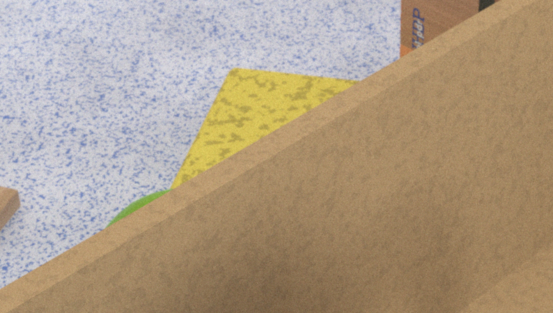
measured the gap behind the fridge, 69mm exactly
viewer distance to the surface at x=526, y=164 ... 487mm
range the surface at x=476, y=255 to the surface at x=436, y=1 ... 95mm
